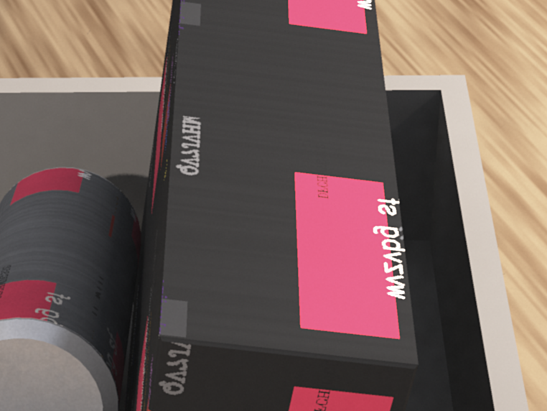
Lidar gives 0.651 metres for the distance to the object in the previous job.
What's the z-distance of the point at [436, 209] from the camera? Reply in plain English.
Seen from the camera, the point at [436, 209] lies at a depth of 0.635 metres.

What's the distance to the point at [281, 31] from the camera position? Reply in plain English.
The distance between the lens and the point at [281, 31] is 0.48 metres.

